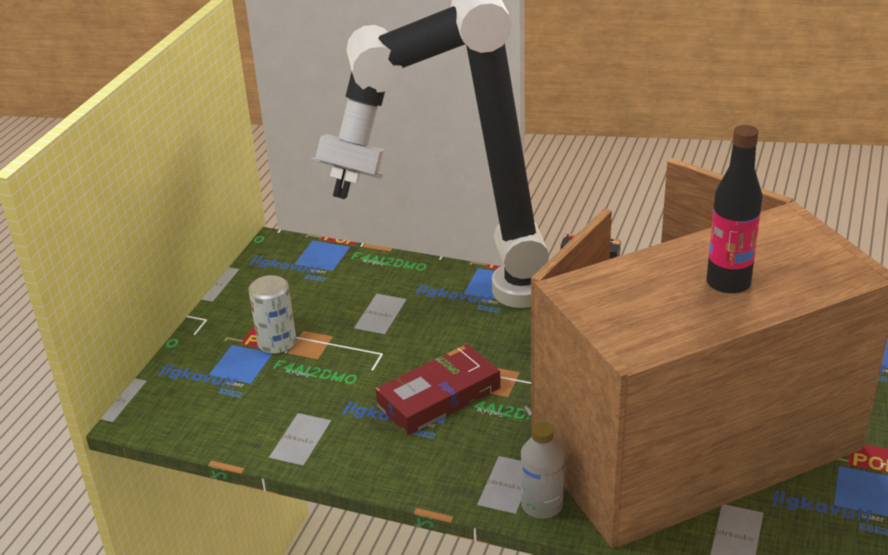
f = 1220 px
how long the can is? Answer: I make the can about 0.13 m.
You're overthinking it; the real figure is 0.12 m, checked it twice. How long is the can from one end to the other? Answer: 0.12 m end to end.
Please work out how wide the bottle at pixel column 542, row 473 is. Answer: 0.05 m wide.
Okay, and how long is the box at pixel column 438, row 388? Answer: 0.17 m.
